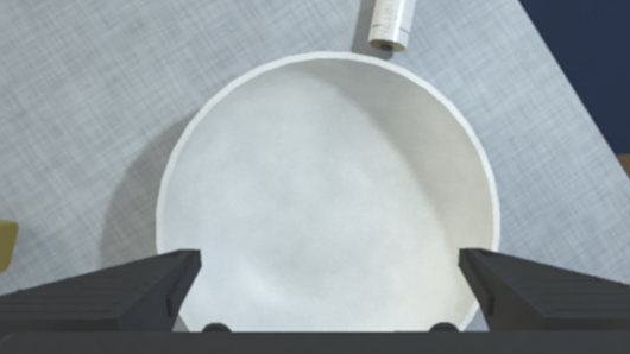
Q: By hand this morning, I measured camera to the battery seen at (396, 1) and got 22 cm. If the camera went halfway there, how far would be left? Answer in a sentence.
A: That would be 11 cm.
